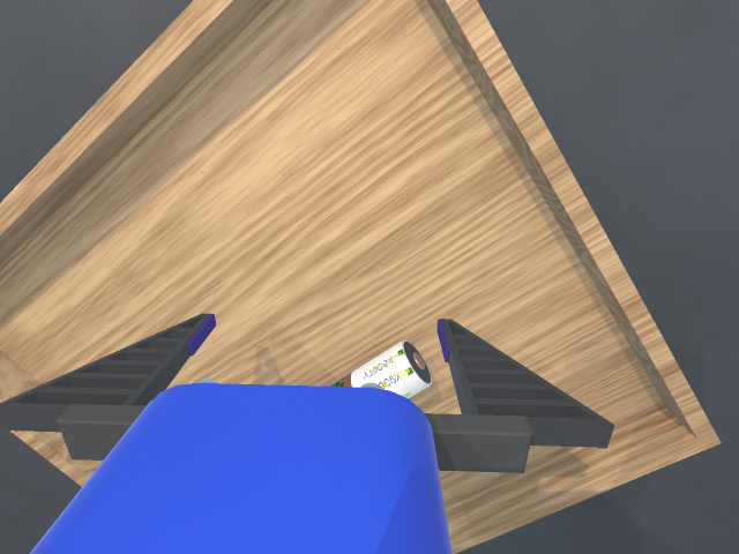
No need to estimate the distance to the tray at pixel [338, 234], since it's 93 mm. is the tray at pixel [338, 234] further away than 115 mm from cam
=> No
